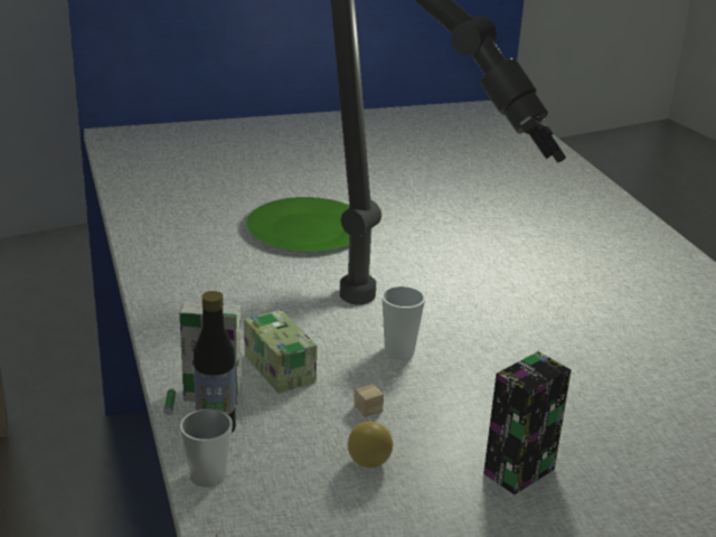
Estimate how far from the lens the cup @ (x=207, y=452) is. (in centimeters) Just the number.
144
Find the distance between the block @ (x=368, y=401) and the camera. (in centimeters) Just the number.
162
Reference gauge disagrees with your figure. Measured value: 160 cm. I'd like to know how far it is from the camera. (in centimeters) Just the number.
160
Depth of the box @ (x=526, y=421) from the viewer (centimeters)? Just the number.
141
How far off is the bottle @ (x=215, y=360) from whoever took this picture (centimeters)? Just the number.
149
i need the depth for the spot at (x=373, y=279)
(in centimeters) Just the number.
193
